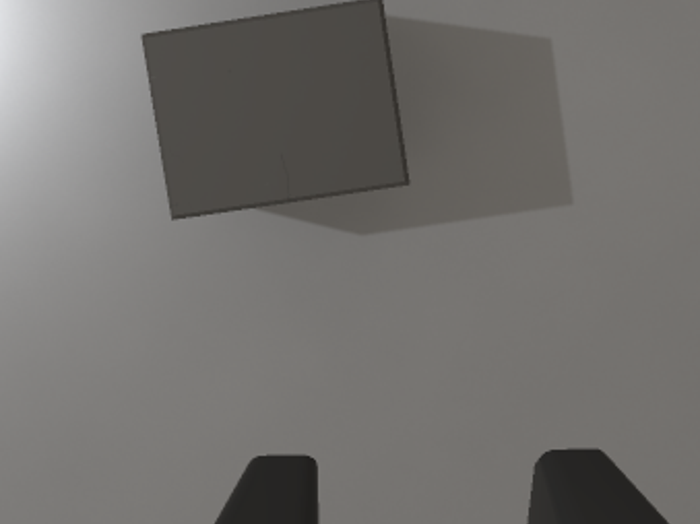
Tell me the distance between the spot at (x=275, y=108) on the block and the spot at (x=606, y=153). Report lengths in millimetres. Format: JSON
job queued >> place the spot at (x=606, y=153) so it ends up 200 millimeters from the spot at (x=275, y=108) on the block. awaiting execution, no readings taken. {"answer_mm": 74}
